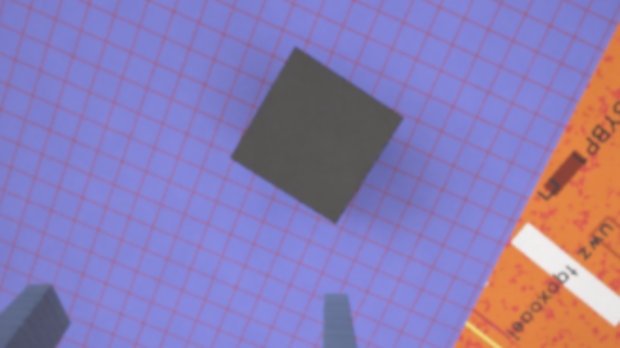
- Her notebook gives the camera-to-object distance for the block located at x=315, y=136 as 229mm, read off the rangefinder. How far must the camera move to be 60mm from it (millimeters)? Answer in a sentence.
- It works out to 169mm.
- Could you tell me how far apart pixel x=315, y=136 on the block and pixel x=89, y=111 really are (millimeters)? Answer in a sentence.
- It comes to 165mm.
